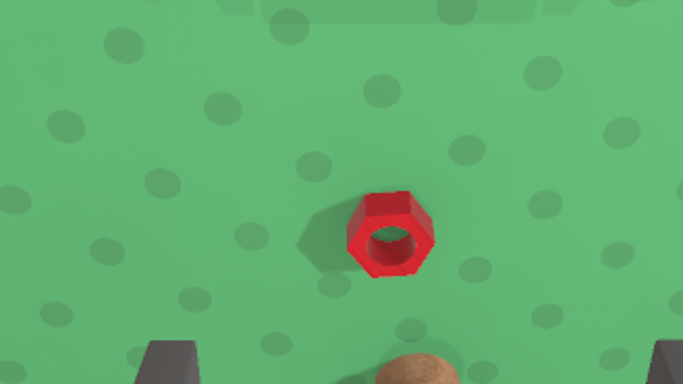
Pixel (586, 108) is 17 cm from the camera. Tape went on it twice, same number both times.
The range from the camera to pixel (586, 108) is 17 cm.
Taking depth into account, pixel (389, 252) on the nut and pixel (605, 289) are 5 cm apart.
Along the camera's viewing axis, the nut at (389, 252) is 18 cm out.
